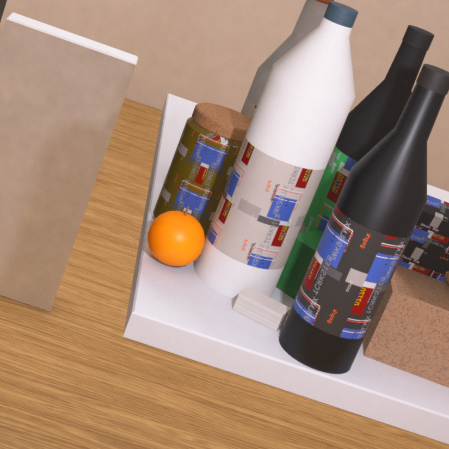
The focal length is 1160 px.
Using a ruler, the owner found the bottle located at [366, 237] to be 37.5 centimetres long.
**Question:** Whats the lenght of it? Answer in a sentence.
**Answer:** Along its longest axis, the bottle located at [366, 237] measures 37.5 centimetres.

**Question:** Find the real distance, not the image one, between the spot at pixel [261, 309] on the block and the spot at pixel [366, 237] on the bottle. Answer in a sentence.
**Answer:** Measured in 3D, the distance from the spot at pixel [261, 309] on the block to the spot at pixel [366, 237] on the bottle is 18.3 centimetres.

